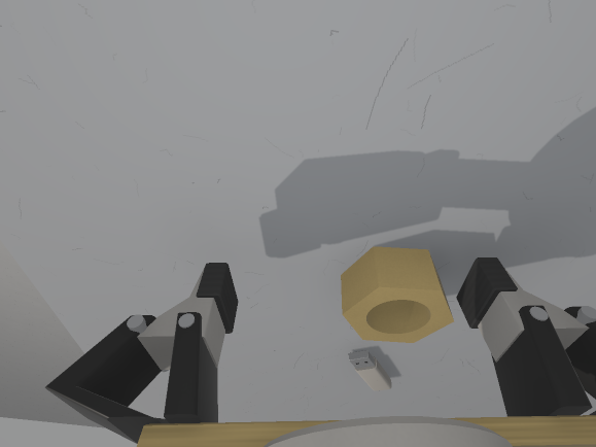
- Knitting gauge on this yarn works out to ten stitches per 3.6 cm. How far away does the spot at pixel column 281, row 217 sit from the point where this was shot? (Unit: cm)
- ~11.7 cm
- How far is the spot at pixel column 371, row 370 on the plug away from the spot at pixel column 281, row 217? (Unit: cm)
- ~12.2 cm
